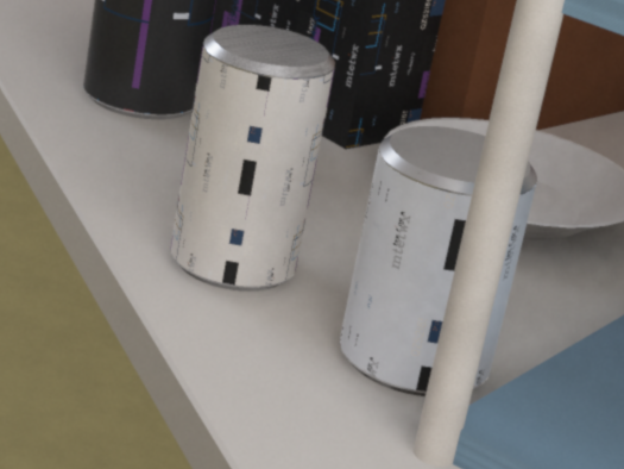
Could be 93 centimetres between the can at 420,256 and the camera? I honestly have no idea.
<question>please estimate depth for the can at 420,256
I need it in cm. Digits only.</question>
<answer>82</answer>
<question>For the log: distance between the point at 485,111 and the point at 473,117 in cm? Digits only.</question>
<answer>1.1</answer>
